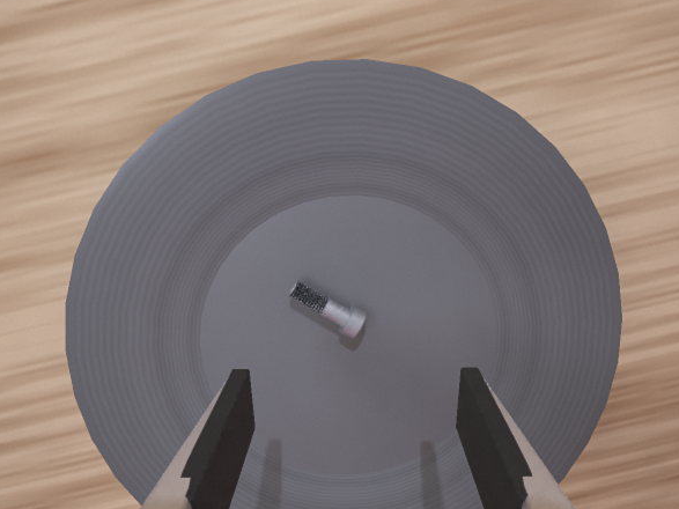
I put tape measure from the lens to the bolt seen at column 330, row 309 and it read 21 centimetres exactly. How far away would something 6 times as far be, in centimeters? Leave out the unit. 126
